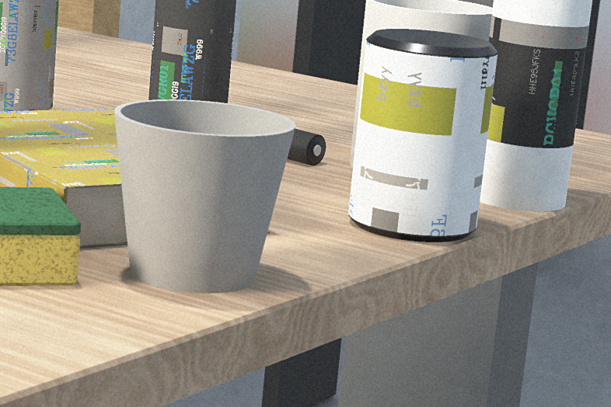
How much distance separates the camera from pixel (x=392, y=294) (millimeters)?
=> 902 millimetres
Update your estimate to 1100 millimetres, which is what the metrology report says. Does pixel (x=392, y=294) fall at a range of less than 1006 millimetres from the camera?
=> no
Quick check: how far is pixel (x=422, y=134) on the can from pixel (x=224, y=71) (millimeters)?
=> 287 millimetres
